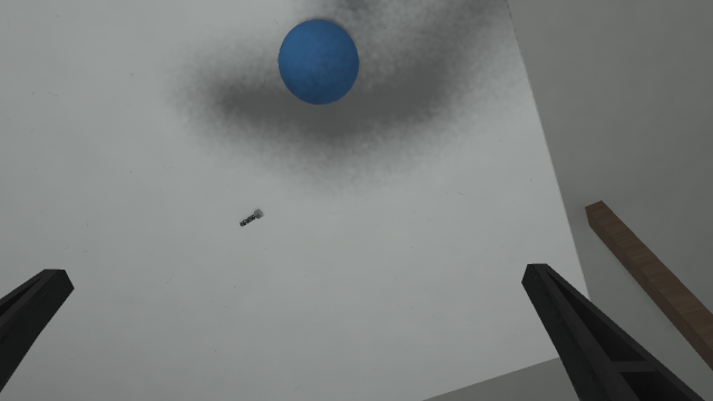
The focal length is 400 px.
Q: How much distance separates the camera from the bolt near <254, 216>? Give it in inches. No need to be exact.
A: 18 inches.
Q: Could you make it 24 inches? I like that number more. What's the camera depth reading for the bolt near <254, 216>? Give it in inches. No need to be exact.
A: 18 inches.
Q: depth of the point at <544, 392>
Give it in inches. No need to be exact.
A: 96 inches.
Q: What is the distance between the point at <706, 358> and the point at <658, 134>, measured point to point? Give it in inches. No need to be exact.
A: 30 inches.
